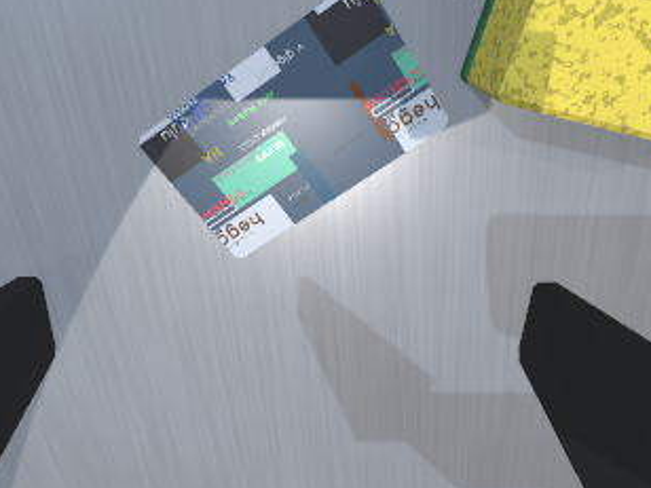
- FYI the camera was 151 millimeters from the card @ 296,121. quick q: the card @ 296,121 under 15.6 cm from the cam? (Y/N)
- Y
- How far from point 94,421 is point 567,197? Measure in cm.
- 18.1 cm
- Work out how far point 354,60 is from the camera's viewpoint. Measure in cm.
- 14.5 cm
